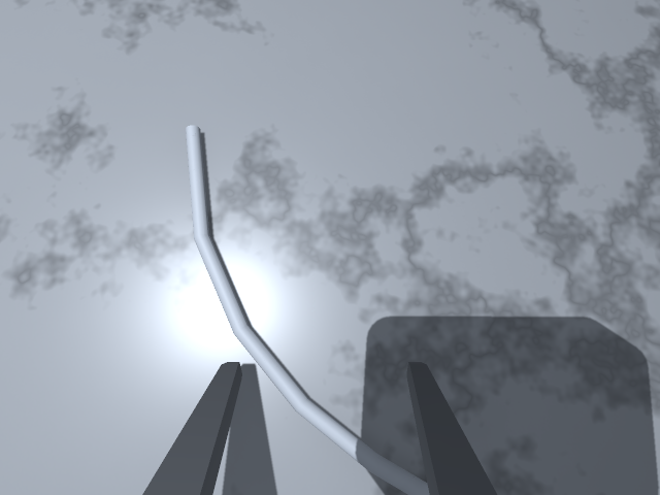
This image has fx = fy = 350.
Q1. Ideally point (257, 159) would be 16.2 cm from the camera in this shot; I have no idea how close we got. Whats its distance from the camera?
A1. approx. 14 cm

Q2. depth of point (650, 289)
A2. approx. 13 cm

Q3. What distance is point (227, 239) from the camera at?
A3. approx. 13.2 cm

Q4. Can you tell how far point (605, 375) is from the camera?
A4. approx. 12.2 cm

